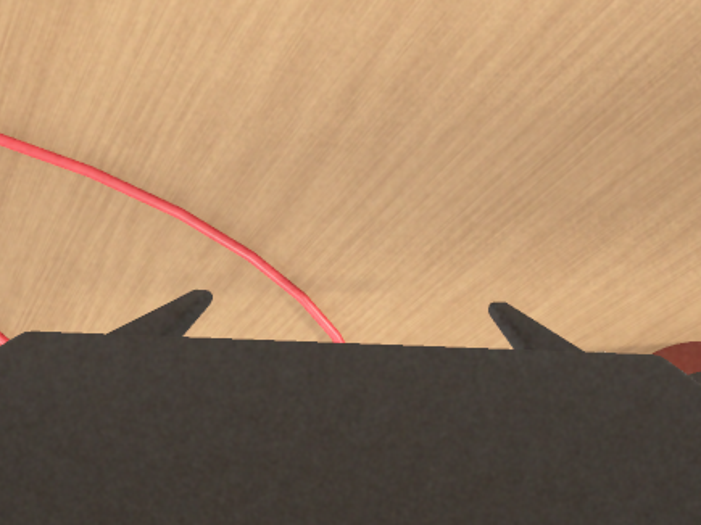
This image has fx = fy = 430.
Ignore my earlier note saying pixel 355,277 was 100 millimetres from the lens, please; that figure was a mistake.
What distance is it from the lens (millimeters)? 169 millimetres from the camera.
